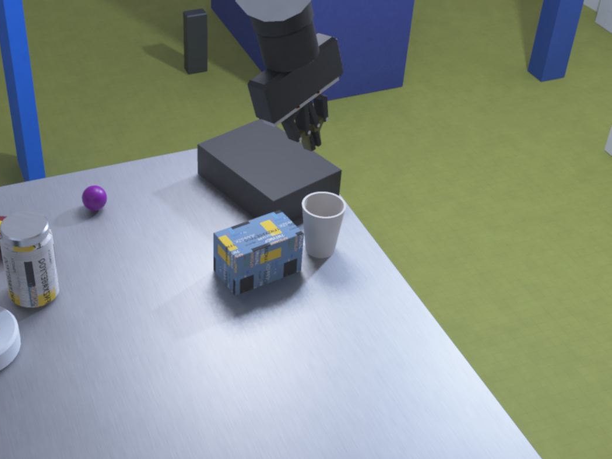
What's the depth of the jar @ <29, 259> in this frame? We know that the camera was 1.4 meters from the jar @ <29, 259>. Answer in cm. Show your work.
Distance = 140.0 cm (as stated)
No estimate is needed, so the answer is 140.0 cm.
